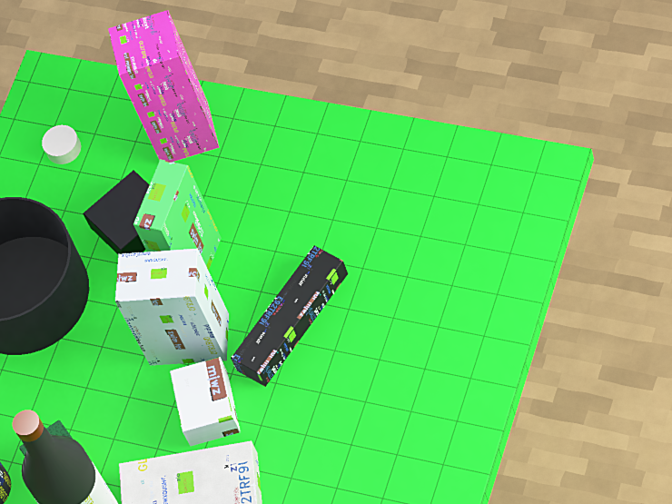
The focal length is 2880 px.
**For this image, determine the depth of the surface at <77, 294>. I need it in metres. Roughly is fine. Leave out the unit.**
3.5

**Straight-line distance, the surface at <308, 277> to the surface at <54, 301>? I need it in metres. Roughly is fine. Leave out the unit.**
0.3

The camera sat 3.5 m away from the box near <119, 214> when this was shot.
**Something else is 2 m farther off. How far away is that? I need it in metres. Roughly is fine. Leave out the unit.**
5.5

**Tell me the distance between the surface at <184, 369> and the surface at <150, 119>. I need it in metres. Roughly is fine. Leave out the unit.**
0.3

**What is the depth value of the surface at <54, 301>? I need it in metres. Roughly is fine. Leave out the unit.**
3.4

